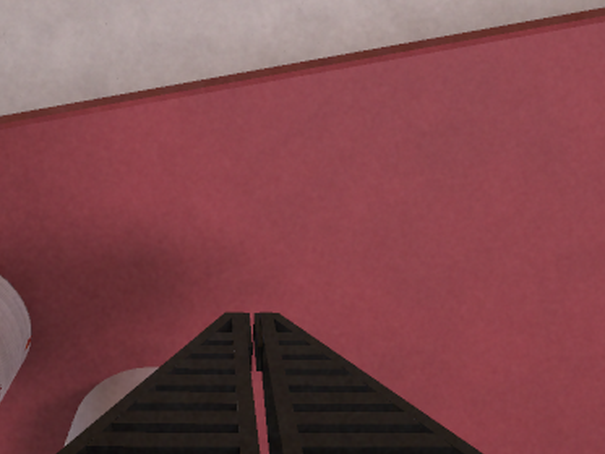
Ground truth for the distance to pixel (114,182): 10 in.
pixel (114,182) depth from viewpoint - 10 in
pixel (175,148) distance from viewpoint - 9.9 in
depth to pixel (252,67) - 44.5 in
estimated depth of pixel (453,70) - 10 in
